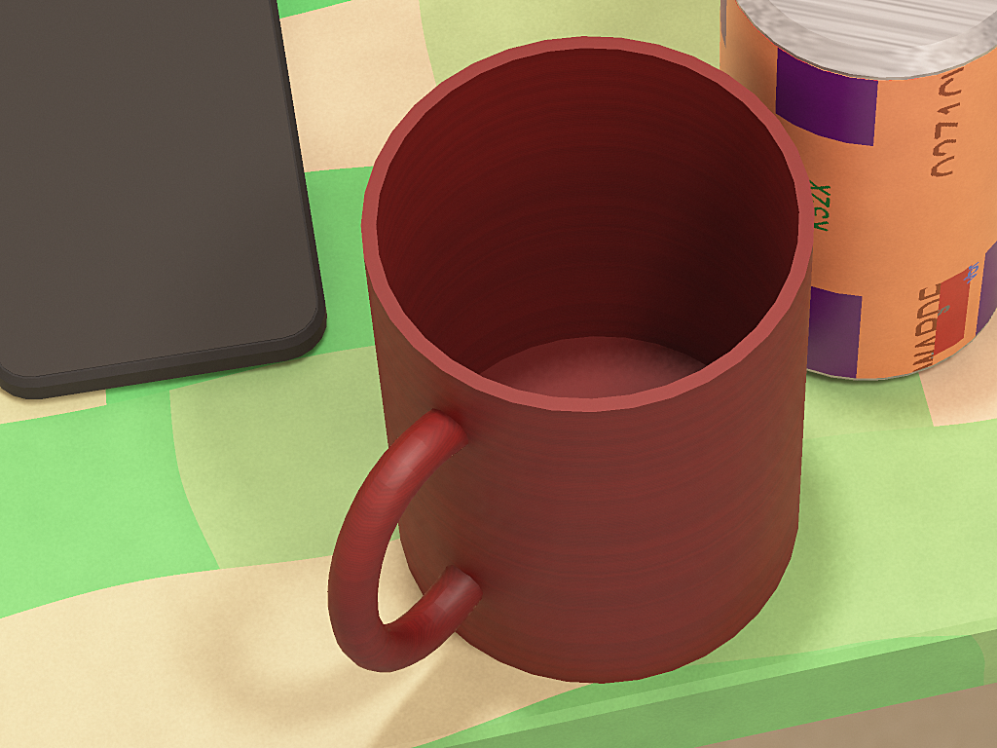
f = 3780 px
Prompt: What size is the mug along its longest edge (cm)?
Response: 14.2 centimeters.

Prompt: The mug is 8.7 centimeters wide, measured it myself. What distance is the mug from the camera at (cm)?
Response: 84.1 centimeters.

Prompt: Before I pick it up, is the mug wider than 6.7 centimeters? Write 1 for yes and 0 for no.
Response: 1

